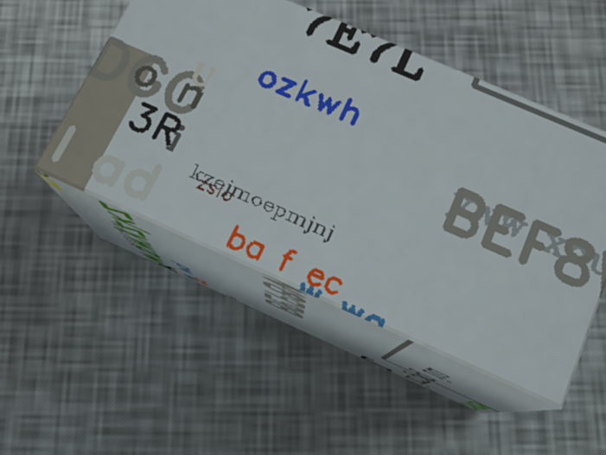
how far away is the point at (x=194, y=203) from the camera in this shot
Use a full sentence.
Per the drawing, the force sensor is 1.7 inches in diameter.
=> Measured from the camera, the point at (x=194, y=203) is 7.3 inches away.
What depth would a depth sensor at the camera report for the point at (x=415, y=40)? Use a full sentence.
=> Relative to the camera, the point at (x=415, y=40) sits at a depth of 11.1 inches.
